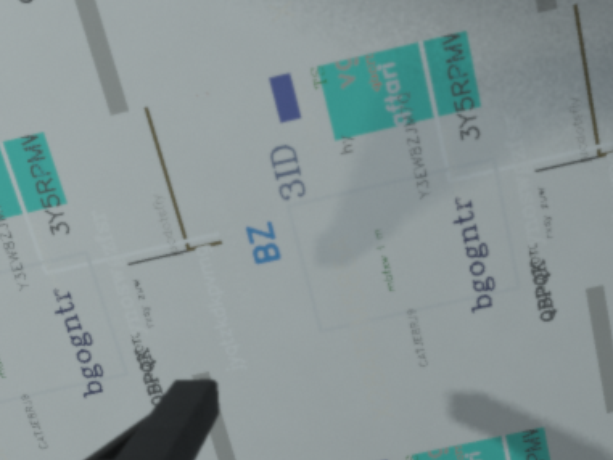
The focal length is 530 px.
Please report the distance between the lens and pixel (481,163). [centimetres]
Roughly 12.6 cm

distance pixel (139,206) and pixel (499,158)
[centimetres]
Roughly 9.1 cm

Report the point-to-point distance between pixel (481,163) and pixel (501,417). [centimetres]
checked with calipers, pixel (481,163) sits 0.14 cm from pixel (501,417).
About 6.9 cm, going by the photo. Is 0.14 cm a typo?

